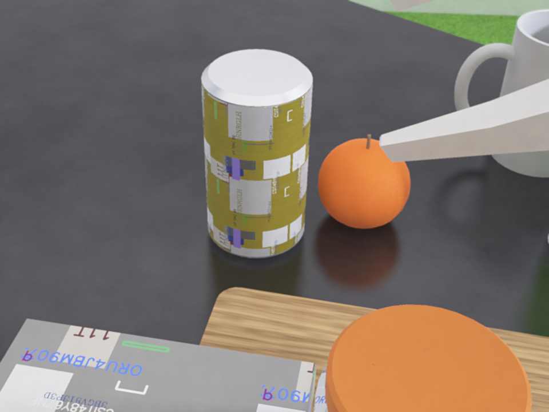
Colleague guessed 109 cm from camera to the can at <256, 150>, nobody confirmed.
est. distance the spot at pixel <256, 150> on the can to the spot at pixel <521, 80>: 22 cm
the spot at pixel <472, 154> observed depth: 29 cm
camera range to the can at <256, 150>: 44 cm
